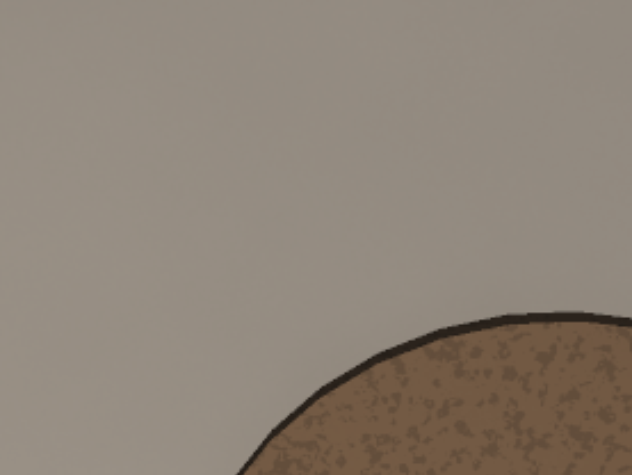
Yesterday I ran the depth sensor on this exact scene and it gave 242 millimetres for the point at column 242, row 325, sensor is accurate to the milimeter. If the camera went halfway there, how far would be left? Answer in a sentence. Going by the figure you gave, it's 121 millimetres.
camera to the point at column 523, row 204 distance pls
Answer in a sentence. The depth of the point at column 523, row 204 is 233 millimetres.
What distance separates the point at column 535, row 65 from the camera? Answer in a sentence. The point at column 535, row 65 is at a depth of 227 millimetres.
